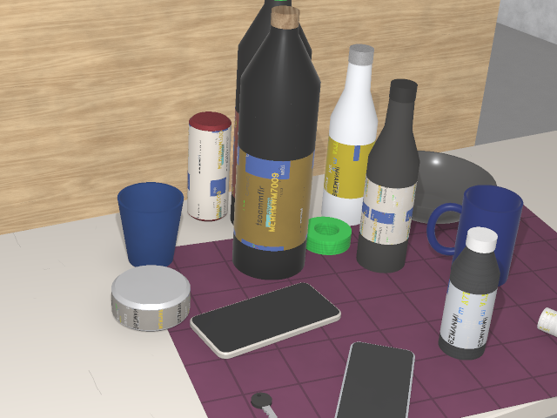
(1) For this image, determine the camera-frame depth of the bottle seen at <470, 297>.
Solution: Around 985 millimetres.
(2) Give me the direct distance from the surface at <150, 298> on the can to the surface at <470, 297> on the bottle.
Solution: Around 332 millimetres.
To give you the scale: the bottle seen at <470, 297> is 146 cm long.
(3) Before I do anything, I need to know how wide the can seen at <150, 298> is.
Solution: Around 83 millimetres.
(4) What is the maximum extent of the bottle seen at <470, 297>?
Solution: It looks closer to 146 millimetres, so I'd double-check that 146 cm.
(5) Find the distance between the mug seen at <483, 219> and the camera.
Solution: Around 1107 millimetres.
